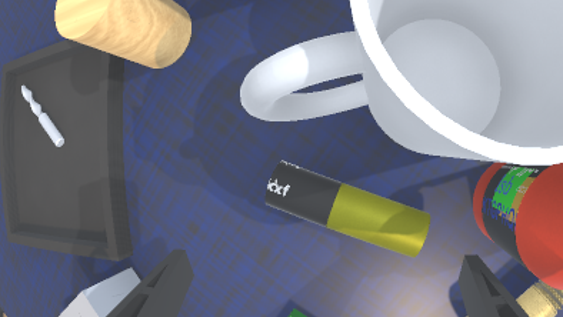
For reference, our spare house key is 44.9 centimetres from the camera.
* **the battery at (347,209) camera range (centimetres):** 14.1
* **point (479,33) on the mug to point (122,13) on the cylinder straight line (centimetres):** 15.6
